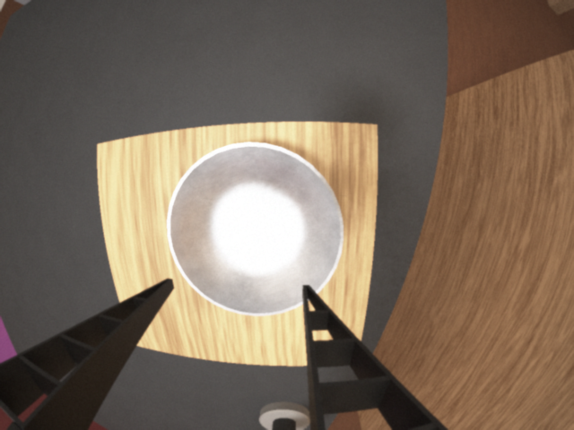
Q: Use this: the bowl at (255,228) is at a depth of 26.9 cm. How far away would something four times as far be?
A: 107.6 cm
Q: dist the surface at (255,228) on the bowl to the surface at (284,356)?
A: about 19.2 cm
